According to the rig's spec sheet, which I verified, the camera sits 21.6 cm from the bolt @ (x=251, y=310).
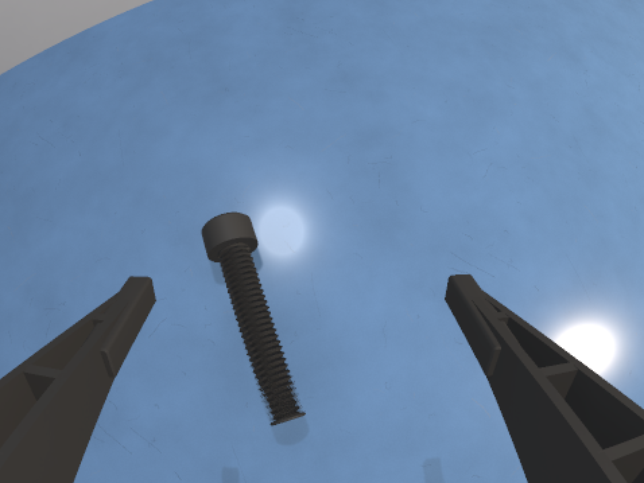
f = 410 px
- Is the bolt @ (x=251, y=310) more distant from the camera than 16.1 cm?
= yep
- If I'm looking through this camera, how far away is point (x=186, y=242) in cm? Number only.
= 25.6
